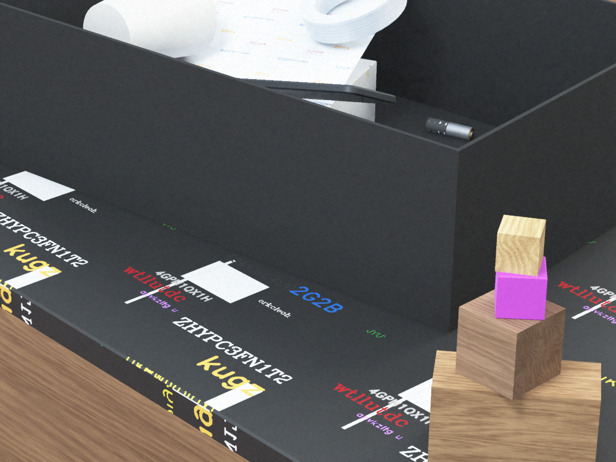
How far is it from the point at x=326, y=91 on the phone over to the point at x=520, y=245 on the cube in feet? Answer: Roughly 1.4 feet.
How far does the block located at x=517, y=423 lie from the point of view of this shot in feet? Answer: Roughly 5.1 feet.
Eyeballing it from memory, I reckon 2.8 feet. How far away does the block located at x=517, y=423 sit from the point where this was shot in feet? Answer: Roughly 5.1 feet.
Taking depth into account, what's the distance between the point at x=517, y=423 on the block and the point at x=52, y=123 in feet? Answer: Roughly 2.1 feet.
